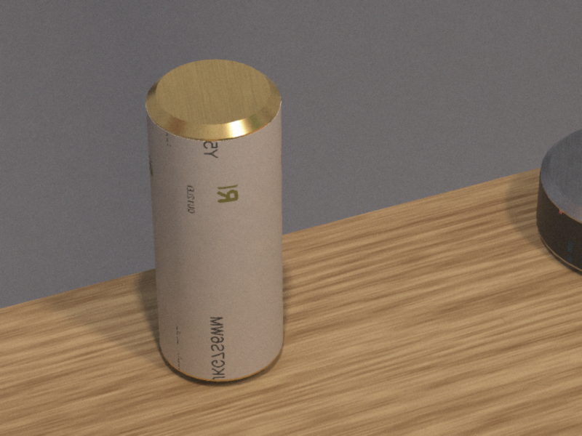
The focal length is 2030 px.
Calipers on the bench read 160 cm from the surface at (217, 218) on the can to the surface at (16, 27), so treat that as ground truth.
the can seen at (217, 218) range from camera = 81.9 cm
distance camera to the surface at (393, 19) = 238.8 cm
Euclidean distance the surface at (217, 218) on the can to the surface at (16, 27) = 160 cm
